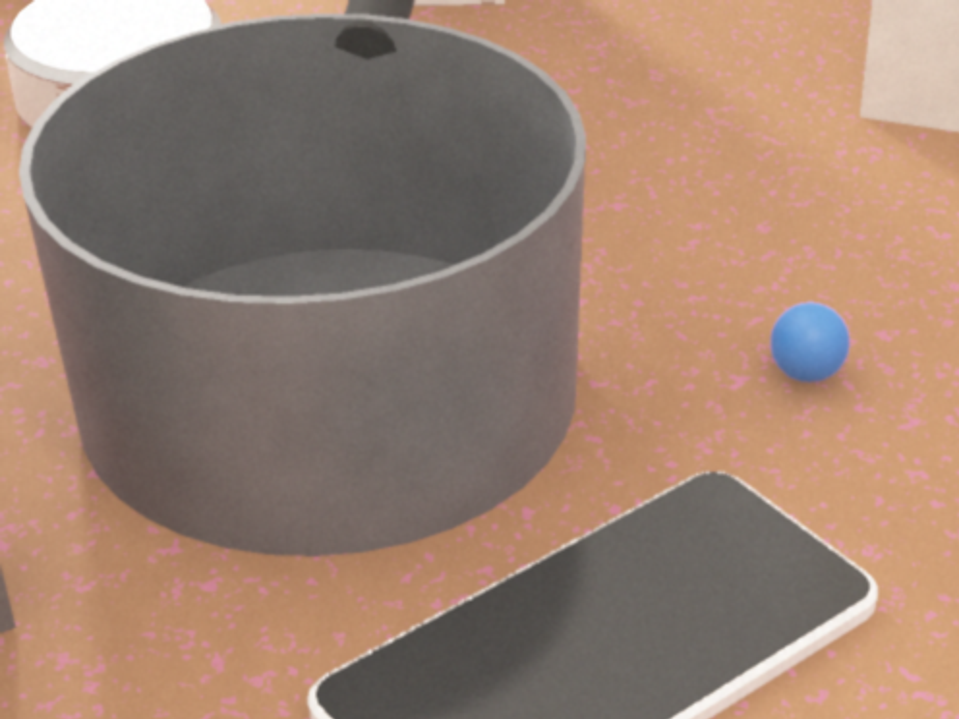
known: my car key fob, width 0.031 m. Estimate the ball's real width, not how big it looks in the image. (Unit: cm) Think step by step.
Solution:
Distance from the camera ≈ 65.8 cm
Endpoints: (782, 370), (837, 315)
Span in pixels = √((837 − 782)² + (370 − 315)²) = 78 px
Focal length ≈ 1980 px
Real span = distance from the camera × span in pixels ÷ focal length = 65.8 × 78 ÷ 1980 = 2.6 cm
